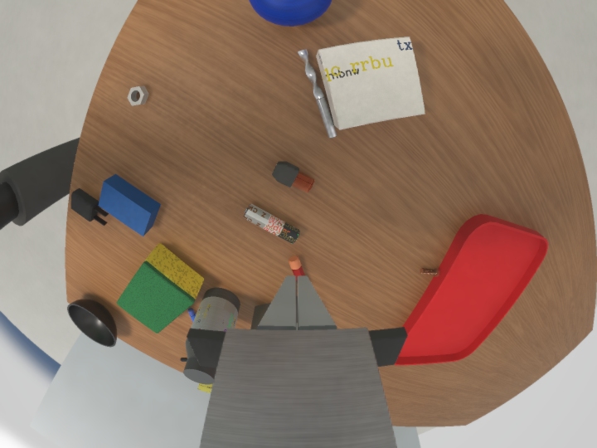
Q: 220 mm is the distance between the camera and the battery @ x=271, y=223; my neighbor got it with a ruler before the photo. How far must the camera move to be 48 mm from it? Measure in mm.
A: 172 mm.
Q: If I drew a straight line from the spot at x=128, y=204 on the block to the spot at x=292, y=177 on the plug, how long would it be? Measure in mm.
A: 156 mm.
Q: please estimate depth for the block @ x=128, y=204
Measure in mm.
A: 204 mm.
